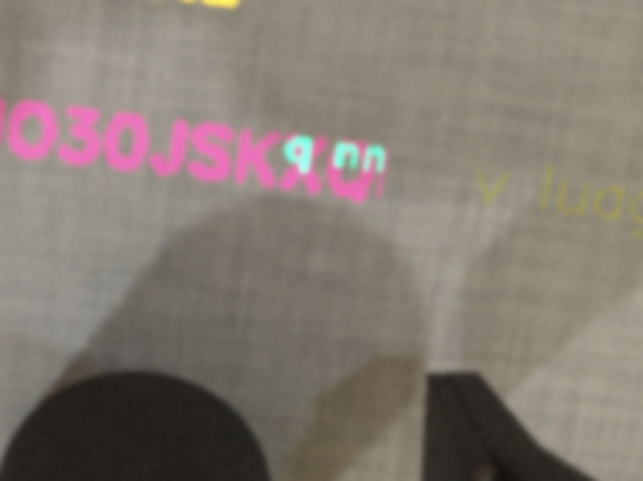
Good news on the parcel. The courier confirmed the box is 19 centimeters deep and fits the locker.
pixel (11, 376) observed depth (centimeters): 15.7
